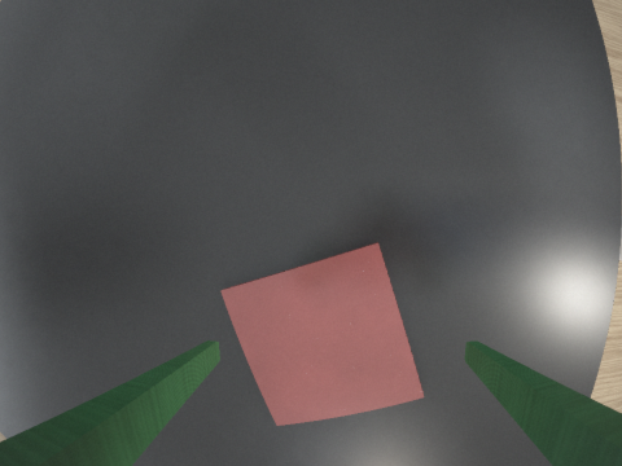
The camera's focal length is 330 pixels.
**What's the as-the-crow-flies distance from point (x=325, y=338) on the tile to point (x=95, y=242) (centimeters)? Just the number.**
21.1

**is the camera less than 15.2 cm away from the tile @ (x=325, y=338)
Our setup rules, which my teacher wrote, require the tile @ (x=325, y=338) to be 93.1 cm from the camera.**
no

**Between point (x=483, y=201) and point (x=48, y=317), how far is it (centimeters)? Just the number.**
42.2

